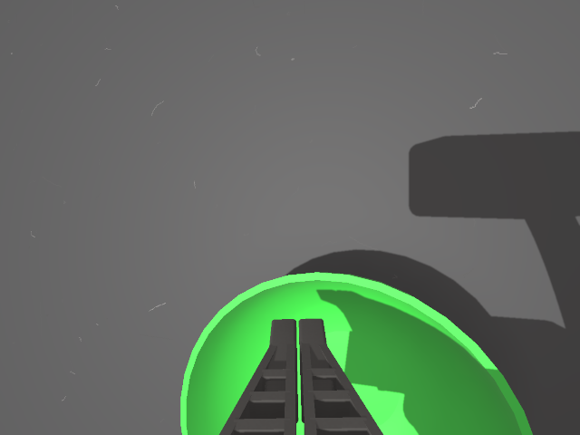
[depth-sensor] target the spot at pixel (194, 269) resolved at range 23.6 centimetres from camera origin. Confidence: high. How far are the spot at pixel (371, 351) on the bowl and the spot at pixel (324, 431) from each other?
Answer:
Around 12 centimetres.
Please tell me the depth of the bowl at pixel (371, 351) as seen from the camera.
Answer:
Around 19.1 centimetres.
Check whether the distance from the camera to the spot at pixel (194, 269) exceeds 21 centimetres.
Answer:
Yep.
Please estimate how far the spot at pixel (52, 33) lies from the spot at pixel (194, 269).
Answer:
Around 25.4 centimetres.
